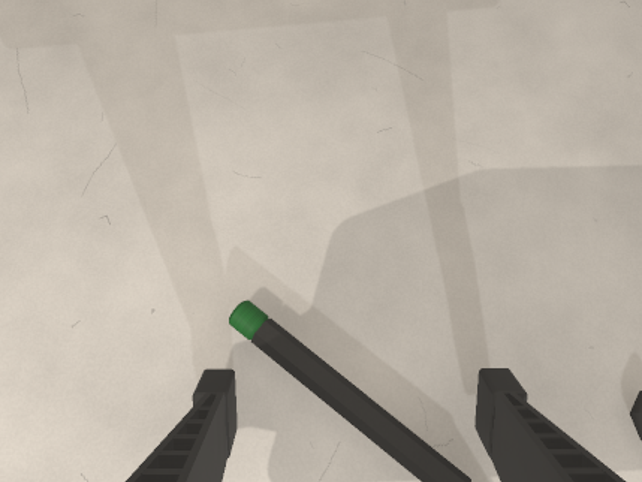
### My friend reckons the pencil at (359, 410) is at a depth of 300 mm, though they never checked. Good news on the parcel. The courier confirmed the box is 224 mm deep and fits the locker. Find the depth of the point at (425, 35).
about 225 mm

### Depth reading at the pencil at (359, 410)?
about 163 mm

